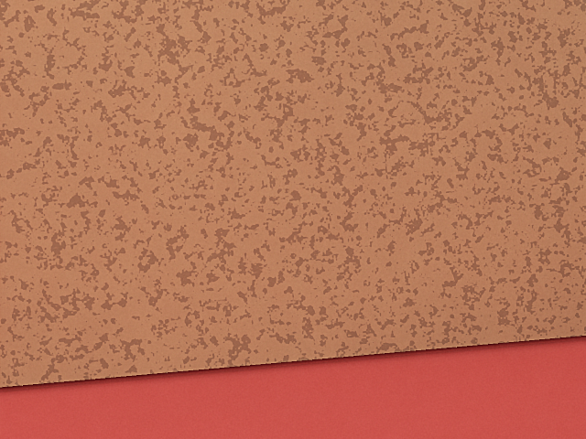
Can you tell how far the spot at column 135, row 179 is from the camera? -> Roughly 0.276 m
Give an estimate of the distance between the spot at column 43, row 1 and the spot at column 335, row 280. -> Roughly 0.088 m
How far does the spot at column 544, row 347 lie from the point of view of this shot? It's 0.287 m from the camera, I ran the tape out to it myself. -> 0.287 m
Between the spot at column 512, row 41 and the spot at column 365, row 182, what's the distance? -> Roughly 0.045 m
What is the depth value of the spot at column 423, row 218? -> Roughly 0.283 m
